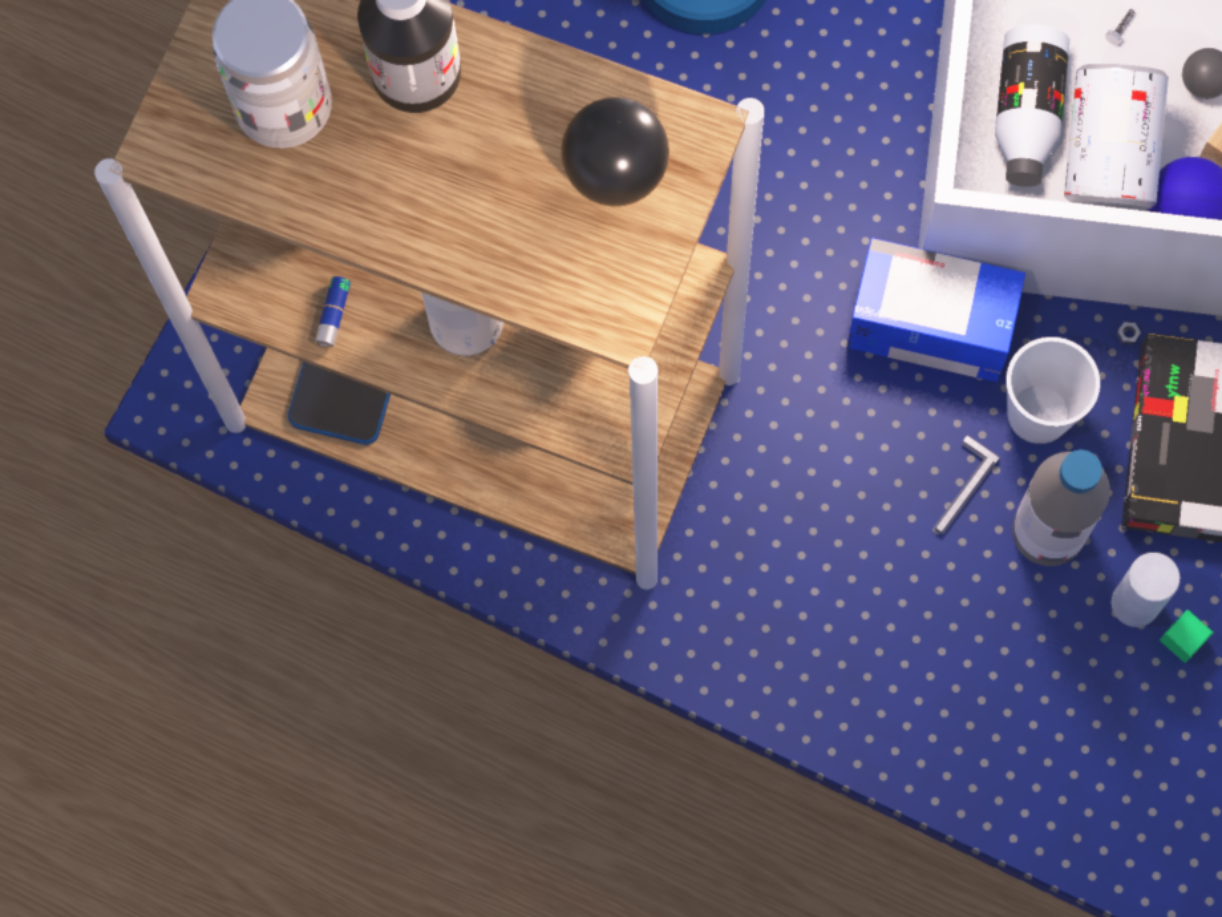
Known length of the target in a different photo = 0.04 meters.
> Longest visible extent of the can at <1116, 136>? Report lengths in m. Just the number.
0.11
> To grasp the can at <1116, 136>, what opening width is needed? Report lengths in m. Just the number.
0.07
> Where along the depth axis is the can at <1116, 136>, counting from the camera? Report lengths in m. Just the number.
2.14
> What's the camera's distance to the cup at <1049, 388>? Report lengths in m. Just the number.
2.19
